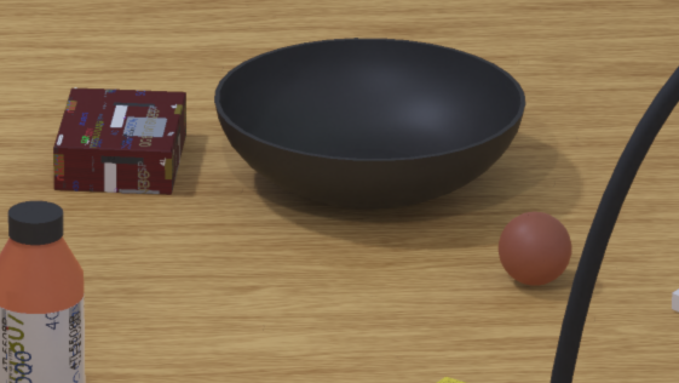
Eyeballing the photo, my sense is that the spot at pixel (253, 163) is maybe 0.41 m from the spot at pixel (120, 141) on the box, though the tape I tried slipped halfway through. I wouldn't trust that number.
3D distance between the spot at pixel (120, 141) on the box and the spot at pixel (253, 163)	0.09 m
